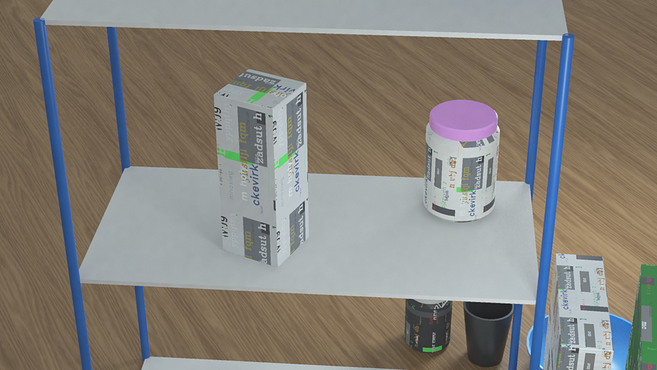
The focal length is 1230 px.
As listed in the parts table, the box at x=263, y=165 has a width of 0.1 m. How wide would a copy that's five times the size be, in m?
0.5 m
